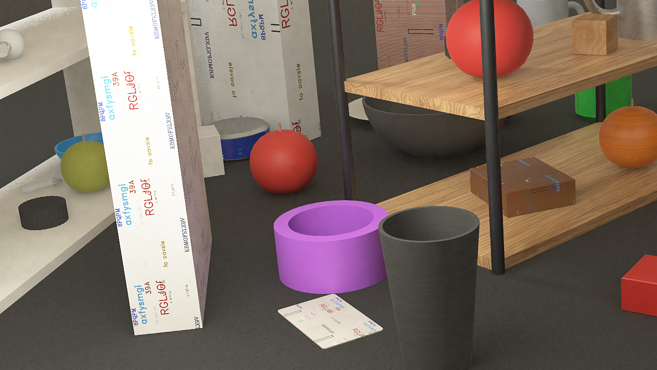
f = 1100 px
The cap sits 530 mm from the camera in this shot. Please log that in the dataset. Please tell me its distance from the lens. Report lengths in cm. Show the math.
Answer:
Depth: about 53.0 cm (given)
So the depth is 53.0 cm.
